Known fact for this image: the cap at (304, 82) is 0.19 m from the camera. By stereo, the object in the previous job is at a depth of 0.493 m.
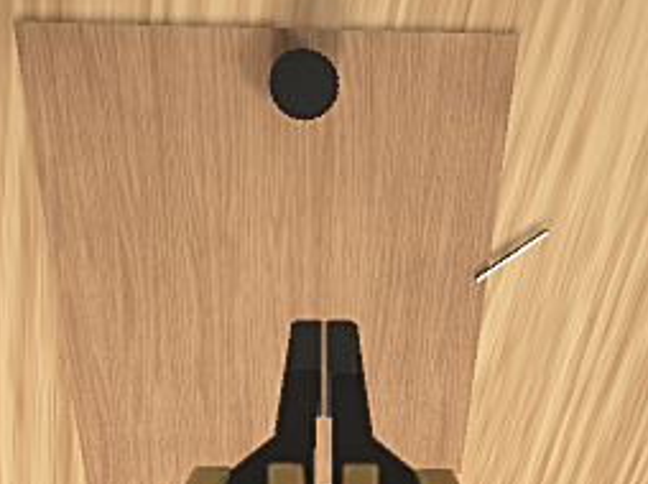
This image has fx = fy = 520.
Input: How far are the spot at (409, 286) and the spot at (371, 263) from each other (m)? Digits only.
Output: 0.023
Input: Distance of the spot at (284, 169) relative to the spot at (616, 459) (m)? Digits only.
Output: 0.26
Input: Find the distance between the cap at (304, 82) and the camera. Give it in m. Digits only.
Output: 0.19
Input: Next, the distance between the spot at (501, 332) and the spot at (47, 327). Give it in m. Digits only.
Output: 0.216
